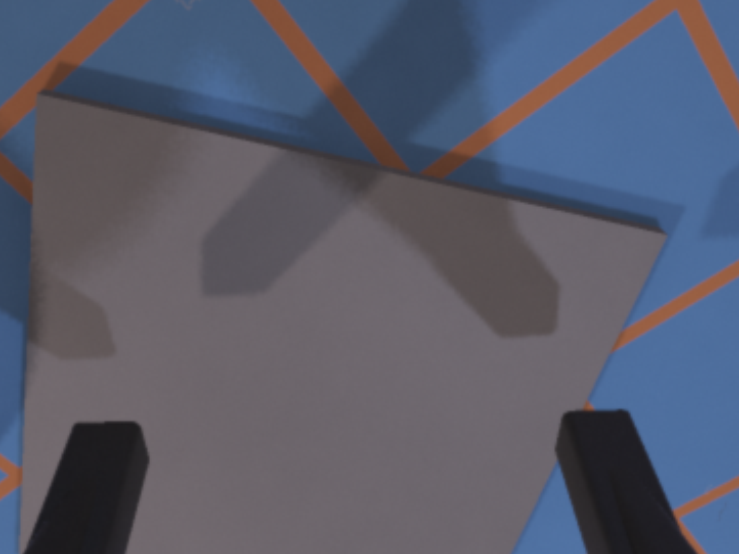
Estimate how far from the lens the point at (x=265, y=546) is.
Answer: Somewhere near 15 cm.
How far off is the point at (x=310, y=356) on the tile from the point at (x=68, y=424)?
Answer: About 4.6 cm.
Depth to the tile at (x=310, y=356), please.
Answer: Its depth is about 13 cm.
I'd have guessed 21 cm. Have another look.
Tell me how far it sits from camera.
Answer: Roughly 13 cm from the viewpoint.
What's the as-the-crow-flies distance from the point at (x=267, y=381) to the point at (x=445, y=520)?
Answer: ~4.9 cm
